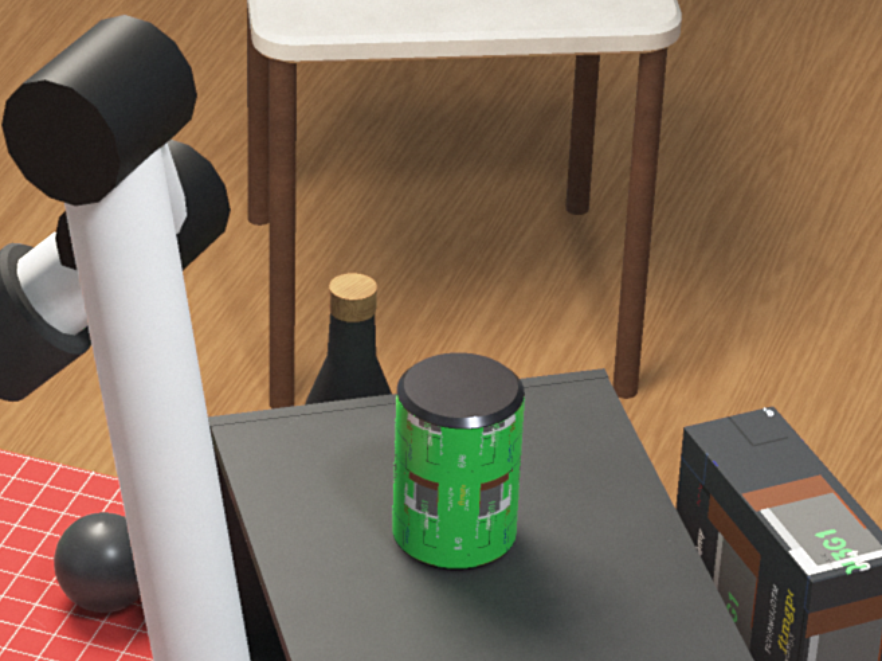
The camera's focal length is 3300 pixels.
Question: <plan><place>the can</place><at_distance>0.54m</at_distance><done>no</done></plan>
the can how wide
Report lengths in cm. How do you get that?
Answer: Distance from the camera ≈ 191.1 cm
Endpoints: (395, 459), (520, 463)
Size in the image = √((520 - 395)² + (463 - 459)²) = 125 px
True size = distance from the camera · size in the image / focal length = 191.1 · 125 / 3300 = 7.2 cm
